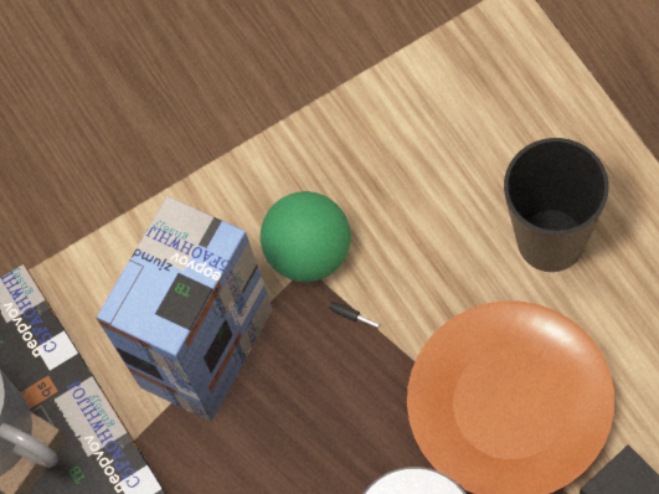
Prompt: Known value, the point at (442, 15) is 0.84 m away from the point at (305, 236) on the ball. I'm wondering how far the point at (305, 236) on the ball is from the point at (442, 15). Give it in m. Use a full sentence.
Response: The direct distance between the point at (305, 236) on the ball and the point at (442, 15) works out to 0.84 m.

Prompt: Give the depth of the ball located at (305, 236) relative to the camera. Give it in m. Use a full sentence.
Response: The ball located at (305, 236) sits 1.21 m from the camera.

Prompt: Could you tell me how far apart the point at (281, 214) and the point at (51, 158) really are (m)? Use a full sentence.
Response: The vector from the point at (281, 214) to the point at (51, 158) has a length of 0.81 m.

